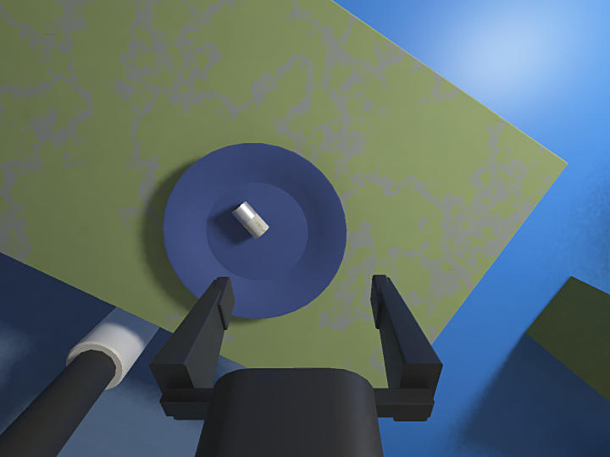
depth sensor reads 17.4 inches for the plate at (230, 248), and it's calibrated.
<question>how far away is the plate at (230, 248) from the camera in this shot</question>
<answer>17.4 inches.</answer>
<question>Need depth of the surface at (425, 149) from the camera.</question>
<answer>~16.6 inches.</answer>
